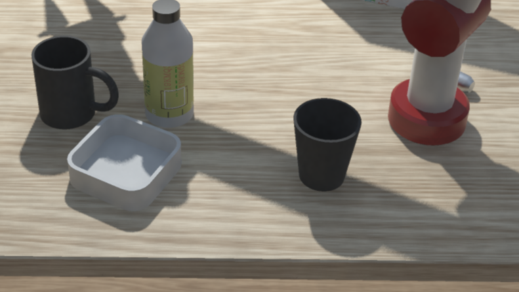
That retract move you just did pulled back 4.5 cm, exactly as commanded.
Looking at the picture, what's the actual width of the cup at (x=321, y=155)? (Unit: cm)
5.9 cm
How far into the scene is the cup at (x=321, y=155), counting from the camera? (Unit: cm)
95.8 cm
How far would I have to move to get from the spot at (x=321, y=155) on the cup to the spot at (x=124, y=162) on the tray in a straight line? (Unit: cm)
21.7 cm
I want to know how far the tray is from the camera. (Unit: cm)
103.2 cm
